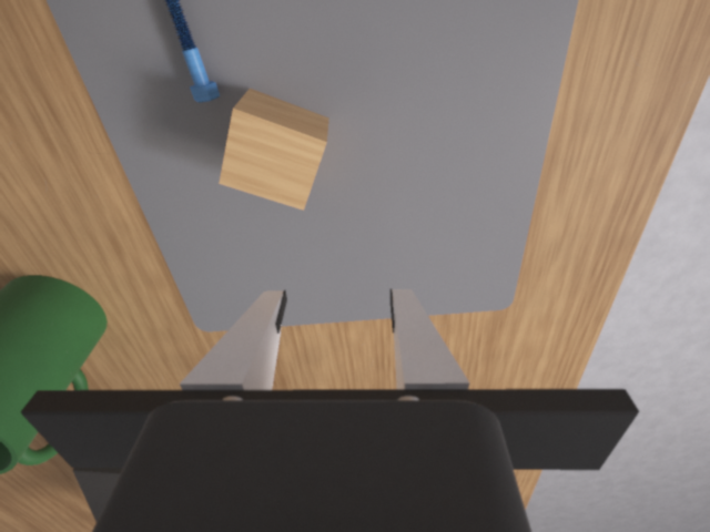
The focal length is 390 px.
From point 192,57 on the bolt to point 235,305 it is 17.8 cm.
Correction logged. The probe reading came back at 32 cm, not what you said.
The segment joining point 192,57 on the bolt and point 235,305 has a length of 32 cm.
